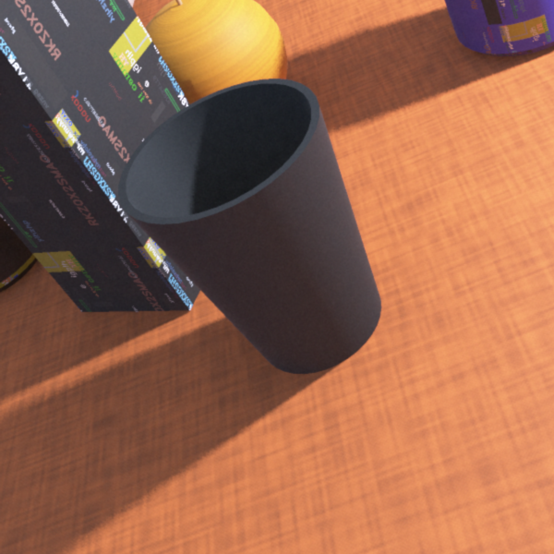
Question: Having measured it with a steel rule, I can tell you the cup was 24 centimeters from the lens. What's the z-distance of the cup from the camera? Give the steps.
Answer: Distance: about 24.0 cm (your figure)
Answer: 24.0 cm
